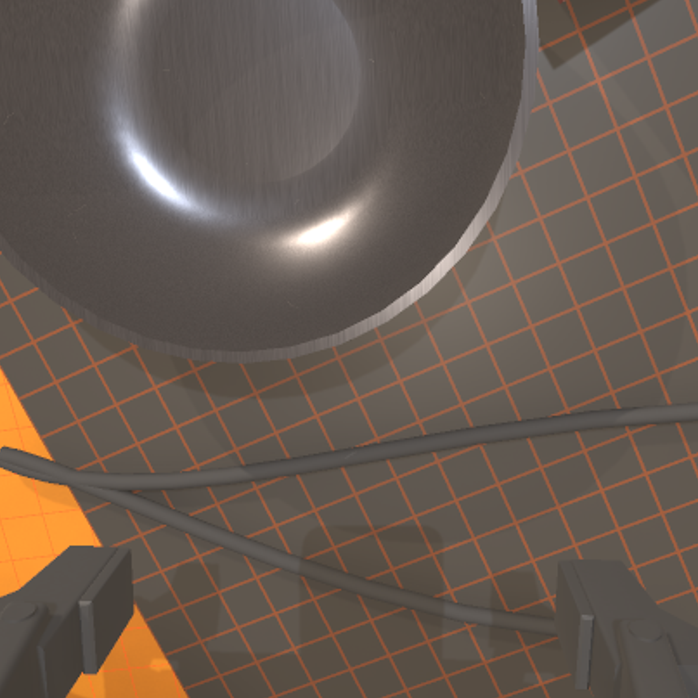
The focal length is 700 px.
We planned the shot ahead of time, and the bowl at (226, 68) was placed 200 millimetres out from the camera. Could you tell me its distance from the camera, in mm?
200
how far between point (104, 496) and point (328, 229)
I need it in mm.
117
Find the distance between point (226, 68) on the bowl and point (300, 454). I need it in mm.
122
